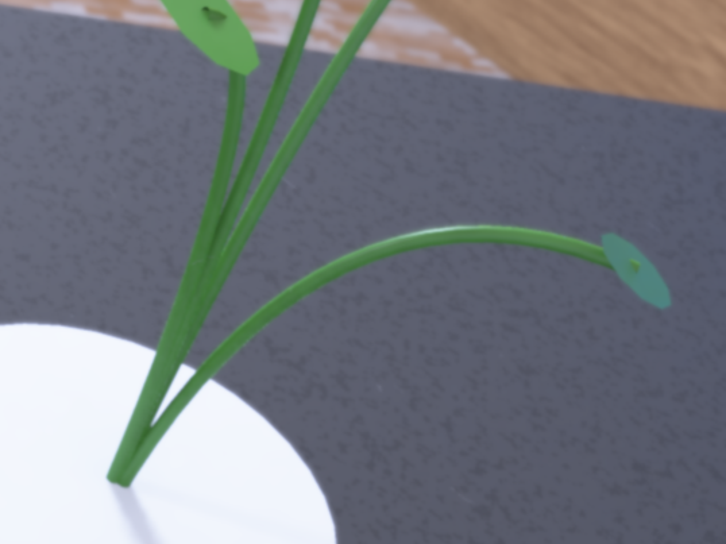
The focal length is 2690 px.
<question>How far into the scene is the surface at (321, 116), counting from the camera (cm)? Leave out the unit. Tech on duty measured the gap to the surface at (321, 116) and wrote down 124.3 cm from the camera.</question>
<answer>124.3</answer>
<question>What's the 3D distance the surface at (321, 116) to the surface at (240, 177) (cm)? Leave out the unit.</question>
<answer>54</answer>
